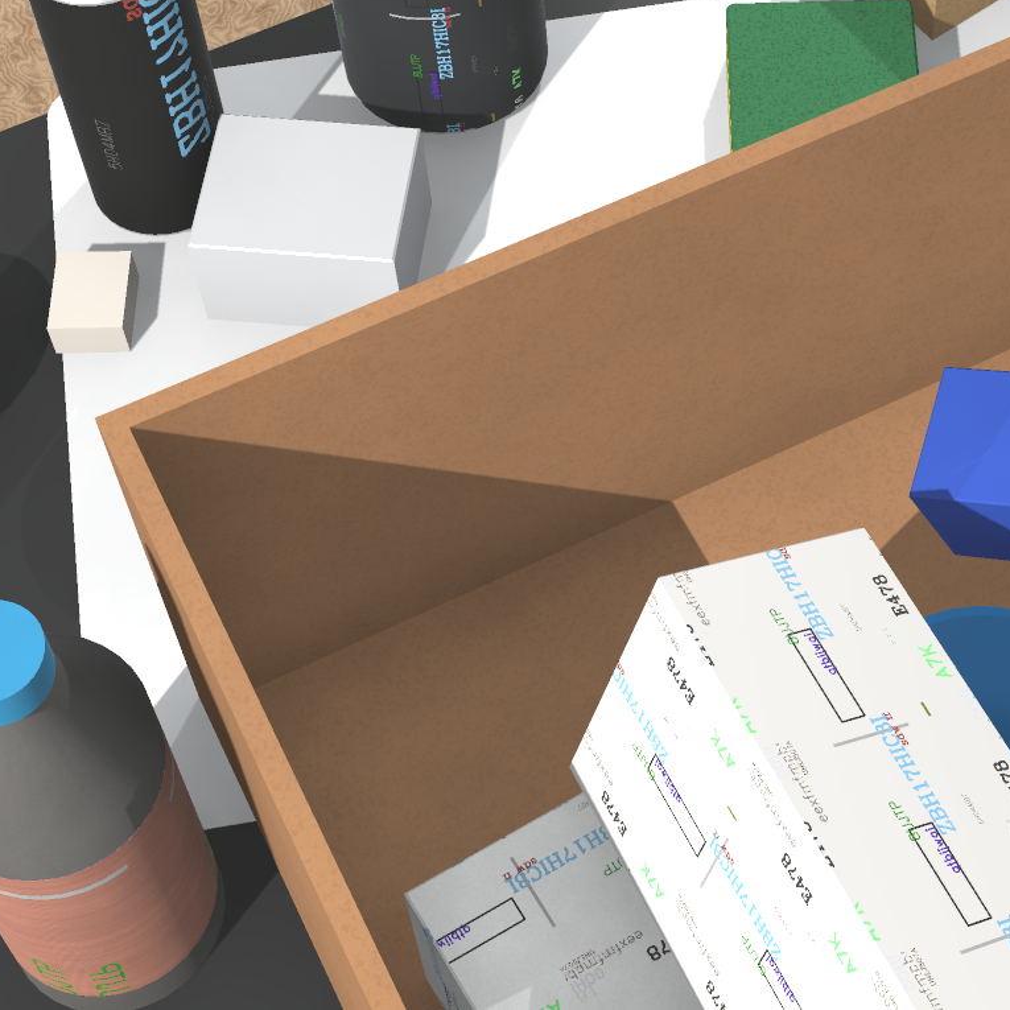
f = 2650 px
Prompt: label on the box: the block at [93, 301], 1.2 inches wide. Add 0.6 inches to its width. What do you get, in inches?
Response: 1.8 inches

